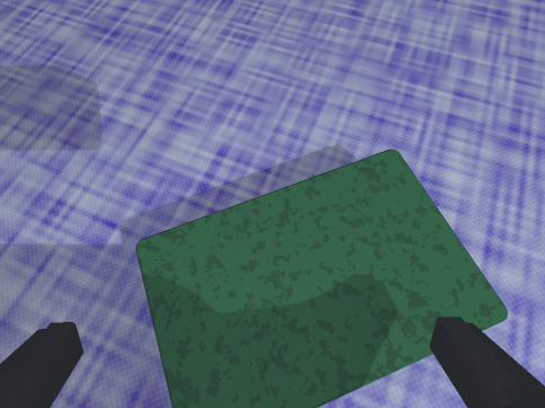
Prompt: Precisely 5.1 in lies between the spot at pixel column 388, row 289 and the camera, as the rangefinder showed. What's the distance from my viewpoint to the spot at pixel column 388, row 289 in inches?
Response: 5.1 in

